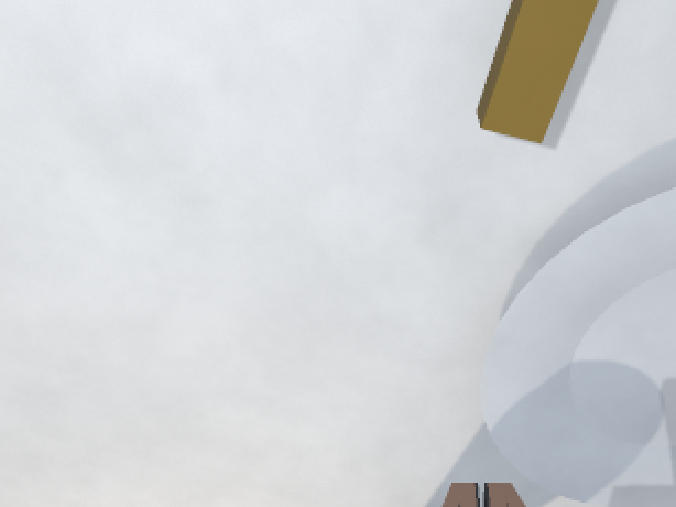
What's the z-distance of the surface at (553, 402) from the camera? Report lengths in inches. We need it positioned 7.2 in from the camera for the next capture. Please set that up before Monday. roughly 14.6 in
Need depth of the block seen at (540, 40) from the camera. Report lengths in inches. roughly 10.1 in
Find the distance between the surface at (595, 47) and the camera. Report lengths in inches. roughly 10.8 in
